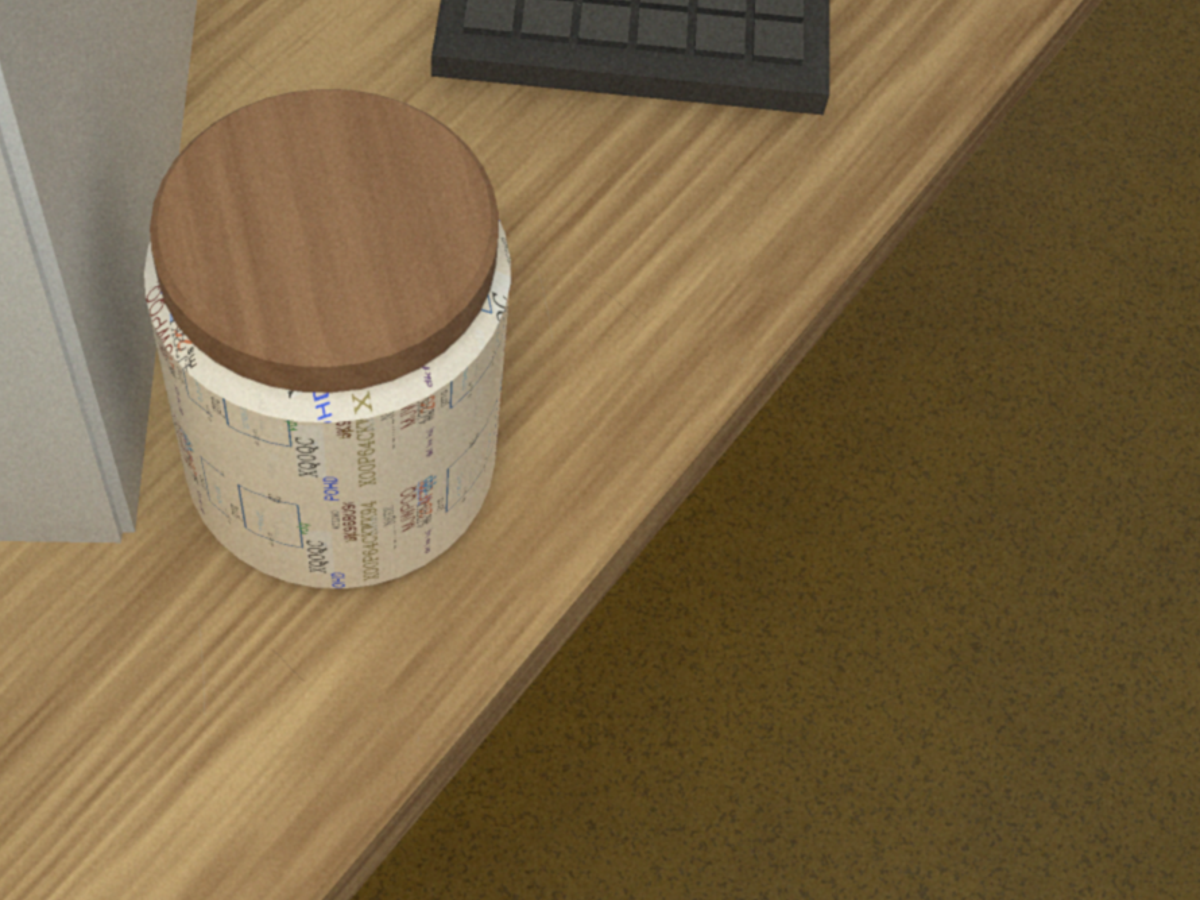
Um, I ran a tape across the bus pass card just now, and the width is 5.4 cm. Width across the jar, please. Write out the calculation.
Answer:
Depth ≈ 40.8 cm
Edge pixels: (155, 338), (504, 338)
Size in pixels = 504 − 155 = 349 px
Focal length ≈ 1720 px
Physical size = depth × size in pixels ÷ focal length = 40.8 × 349 ÷ 1720 = 8.3 cm
